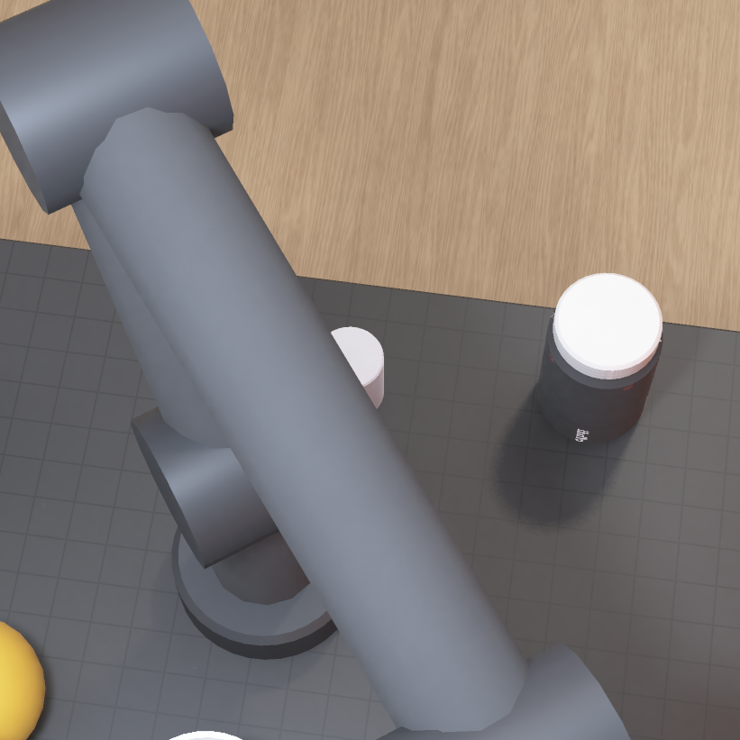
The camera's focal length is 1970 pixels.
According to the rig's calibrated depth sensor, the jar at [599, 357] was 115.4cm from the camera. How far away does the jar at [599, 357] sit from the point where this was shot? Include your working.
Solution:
Depth ≈ 115.4 cm (from the question)
So the depth is 115.4 cm.
